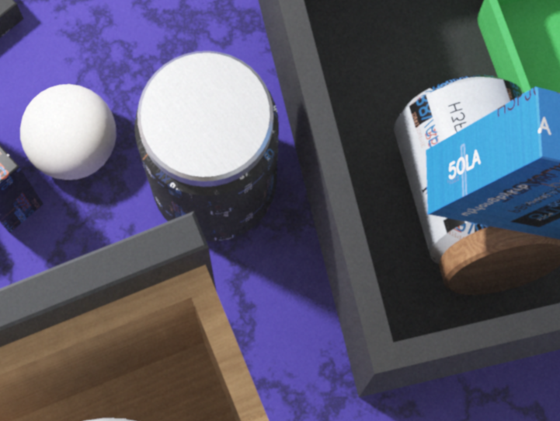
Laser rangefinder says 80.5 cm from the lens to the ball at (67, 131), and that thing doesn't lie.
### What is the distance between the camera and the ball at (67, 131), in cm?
80.5 cm.

